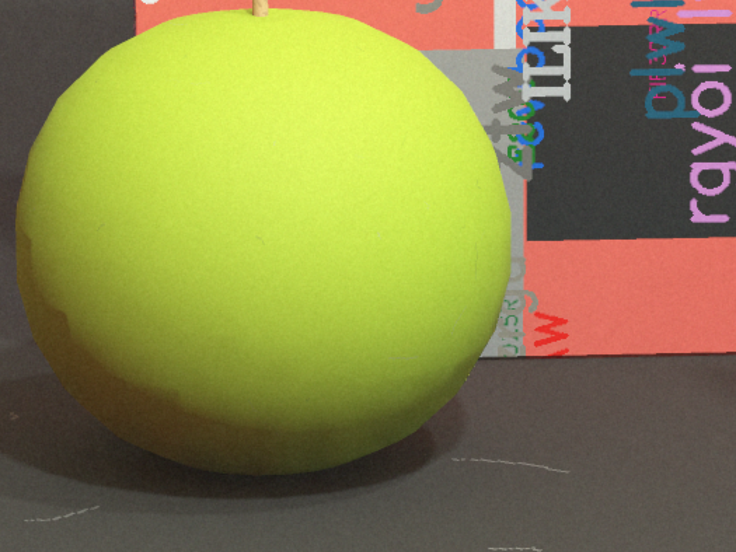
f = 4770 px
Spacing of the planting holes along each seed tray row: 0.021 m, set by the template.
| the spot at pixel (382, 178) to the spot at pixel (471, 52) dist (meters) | 0.091 |
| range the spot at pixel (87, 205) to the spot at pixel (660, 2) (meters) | 0.13 |
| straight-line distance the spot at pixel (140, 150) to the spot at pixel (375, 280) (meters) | 0.042 |
